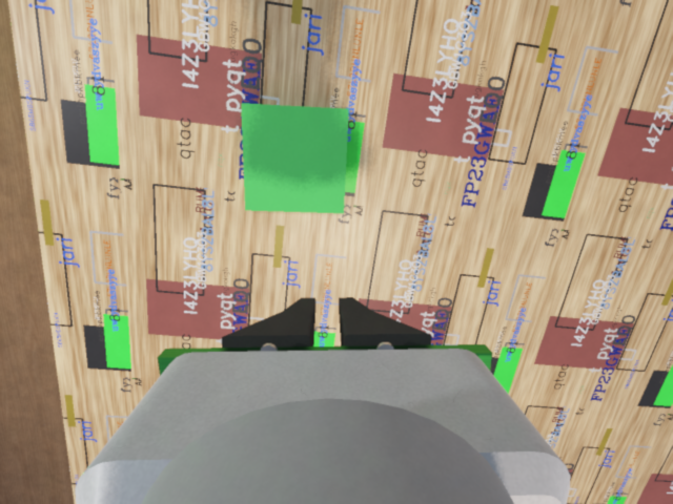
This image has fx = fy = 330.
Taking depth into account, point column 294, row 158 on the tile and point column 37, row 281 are 151.3 centimetres apart.
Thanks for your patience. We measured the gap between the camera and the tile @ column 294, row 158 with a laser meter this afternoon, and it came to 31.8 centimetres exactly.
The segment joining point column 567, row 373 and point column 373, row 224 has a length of 31.8 centimetres.
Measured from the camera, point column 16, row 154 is 118.3 centimetres away.
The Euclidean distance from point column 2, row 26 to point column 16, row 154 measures 40.2 centimetres.
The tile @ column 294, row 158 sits 31.8 centimetres from the camera.
